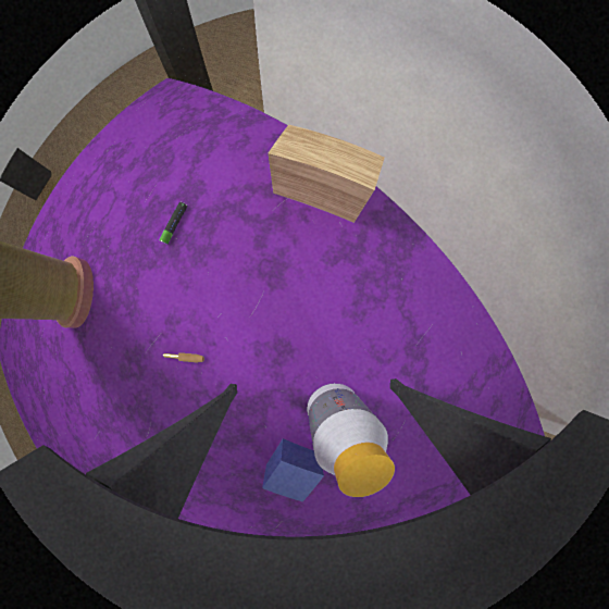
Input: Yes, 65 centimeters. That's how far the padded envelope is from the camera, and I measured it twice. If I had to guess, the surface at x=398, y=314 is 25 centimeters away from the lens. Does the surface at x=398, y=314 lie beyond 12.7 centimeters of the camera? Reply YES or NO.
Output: YES
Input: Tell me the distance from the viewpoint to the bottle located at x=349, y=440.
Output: It's roughly 10.1 centimeters from the lens.
